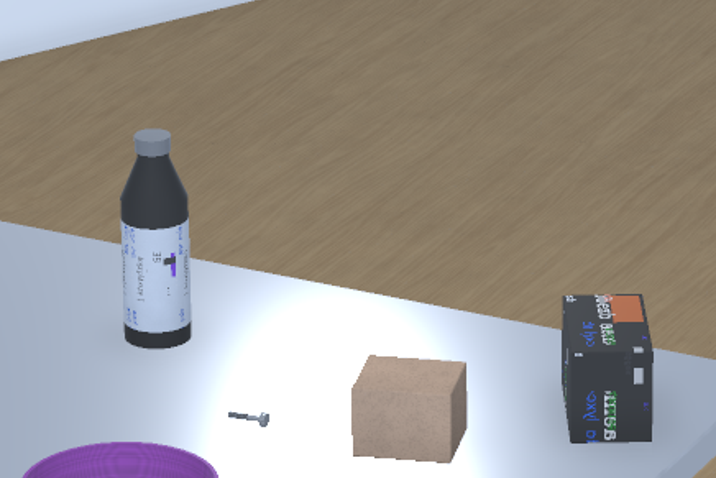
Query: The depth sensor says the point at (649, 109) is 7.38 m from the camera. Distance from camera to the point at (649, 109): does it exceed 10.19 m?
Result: No
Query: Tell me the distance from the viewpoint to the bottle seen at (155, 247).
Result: 4.57 m
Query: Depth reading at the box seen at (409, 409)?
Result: 4.35 m
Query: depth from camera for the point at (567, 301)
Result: 4.47 m
